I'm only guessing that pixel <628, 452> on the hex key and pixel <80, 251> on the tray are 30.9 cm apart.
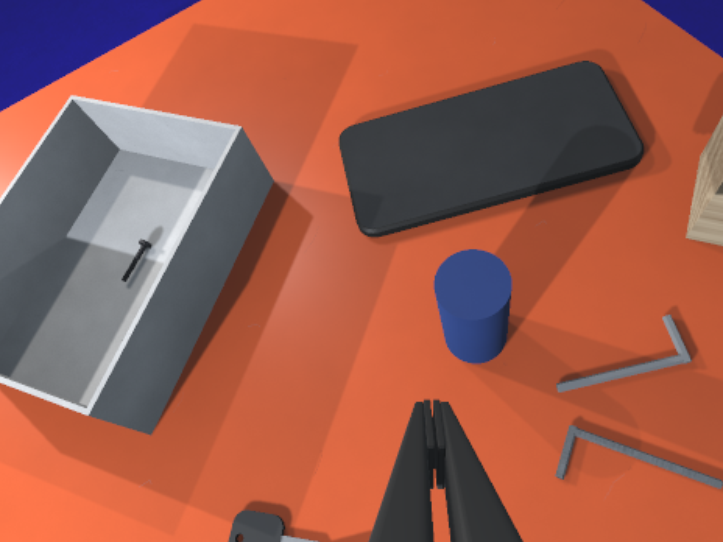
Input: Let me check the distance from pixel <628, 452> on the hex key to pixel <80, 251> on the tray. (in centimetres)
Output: 31.2 cm
